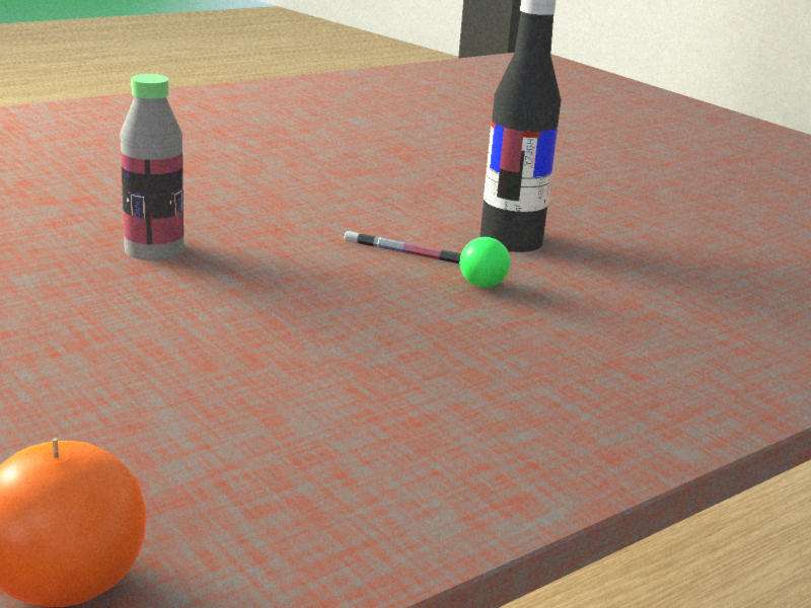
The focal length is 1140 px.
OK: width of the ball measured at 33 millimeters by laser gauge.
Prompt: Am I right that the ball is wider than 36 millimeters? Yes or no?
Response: no

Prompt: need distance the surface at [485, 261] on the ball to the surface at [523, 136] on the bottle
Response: 106 millimeters

